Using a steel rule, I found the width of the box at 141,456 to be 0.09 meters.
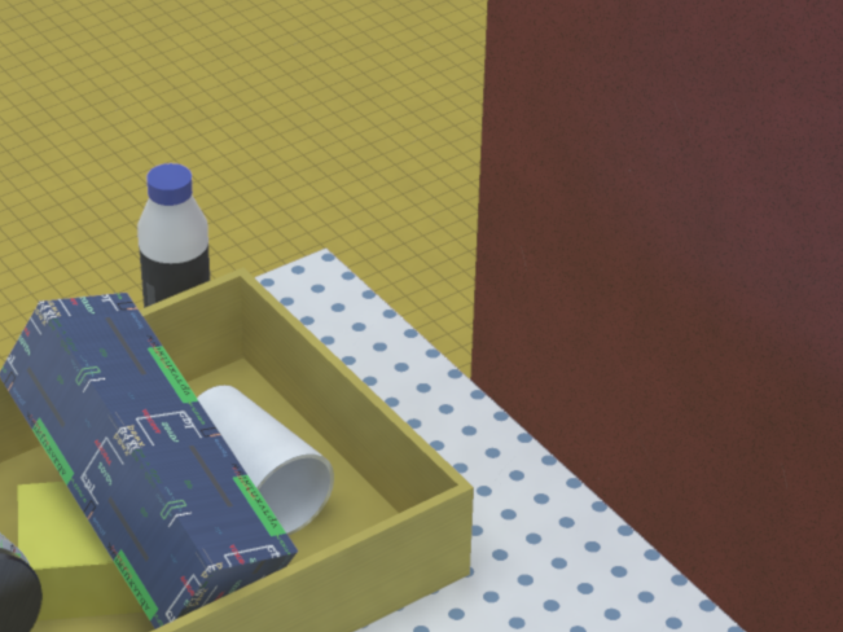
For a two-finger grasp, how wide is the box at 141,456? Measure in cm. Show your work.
Physical span = 9.0 cm (your figure)
There's nothing to calculate: the width is 9.0 cm.
